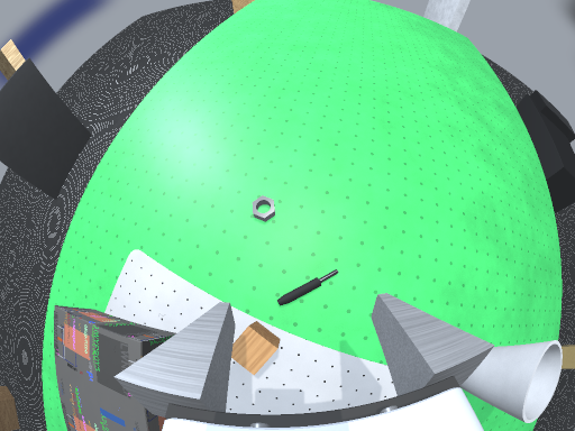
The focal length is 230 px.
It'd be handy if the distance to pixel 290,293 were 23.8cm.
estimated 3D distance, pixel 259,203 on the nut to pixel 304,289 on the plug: 8.6cm.
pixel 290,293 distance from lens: 17.3cm.
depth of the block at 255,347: 13cm.
